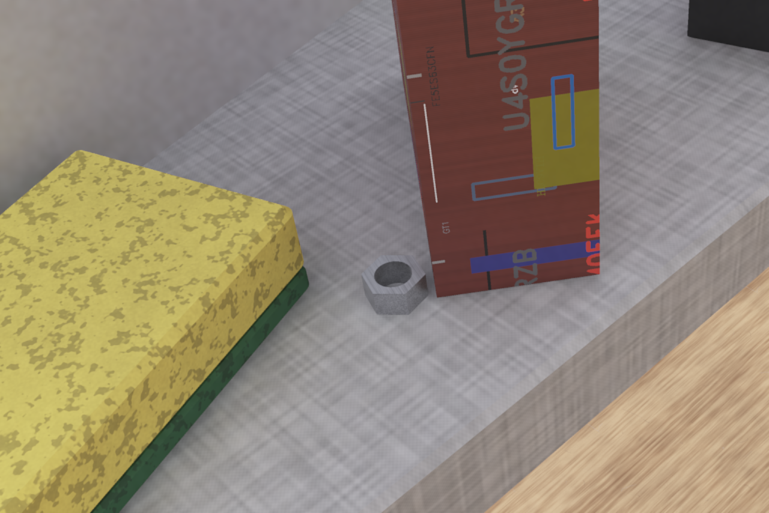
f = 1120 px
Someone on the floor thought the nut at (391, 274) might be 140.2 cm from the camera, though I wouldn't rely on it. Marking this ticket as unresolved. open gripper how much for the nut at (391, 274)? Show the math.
Depth ≈ 25.2 cm
Edges: (363, 285), (426, 285)
Span in pixels = 426 - 363 = 63 px
Actual span = depth × span in pixels / focal length = 25.2 × 63 / 1120 = 1.4 cm
